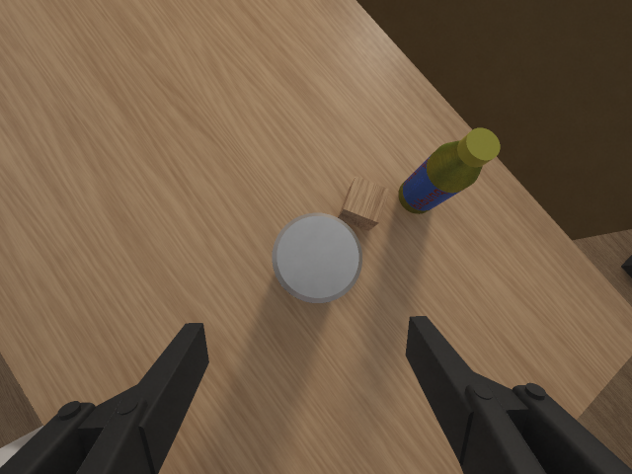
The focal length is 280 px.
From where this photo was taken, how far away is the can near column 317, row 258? approximately 222 millimetres
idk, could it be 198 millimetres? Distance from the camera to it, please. approximately 222 millimetres
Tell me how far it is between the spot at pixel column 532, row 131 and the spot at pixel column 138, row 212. approximately 781 millimetres
